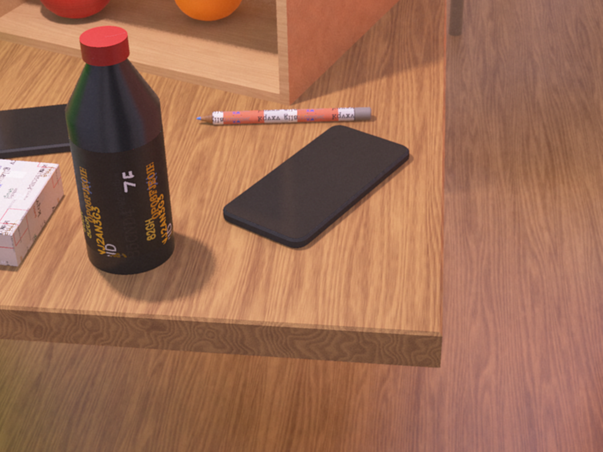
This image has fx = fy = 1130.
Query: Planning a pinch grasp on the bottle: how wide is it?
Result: I'd put it at 6 centimetres.
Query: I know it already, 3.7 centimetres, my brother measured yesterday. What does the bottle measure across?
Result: The stated value is 3.7 centimetres.
